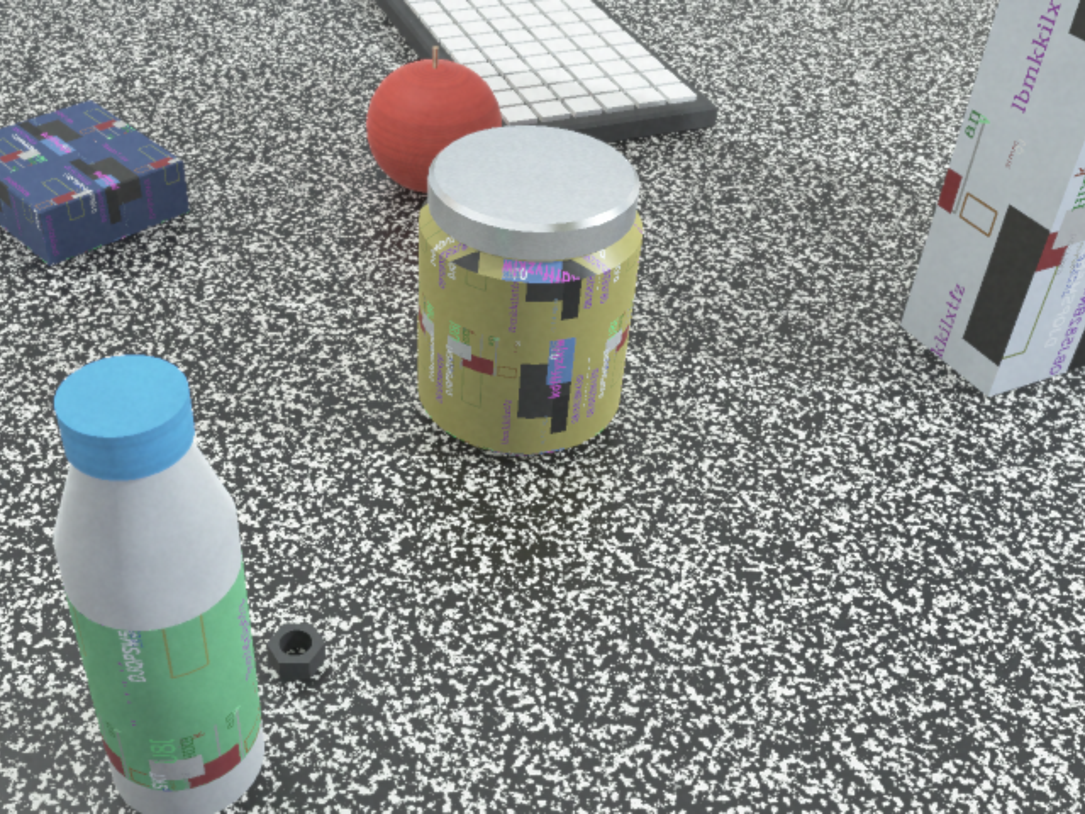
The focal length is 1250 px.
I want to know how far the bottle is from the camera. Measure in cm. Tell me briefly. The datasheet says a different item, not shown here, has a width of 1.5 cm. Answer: That's 29.6 centimetres.
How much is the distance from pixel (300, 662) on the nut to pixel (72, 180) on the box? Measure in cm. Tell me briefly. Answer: ~29.2 centimetres
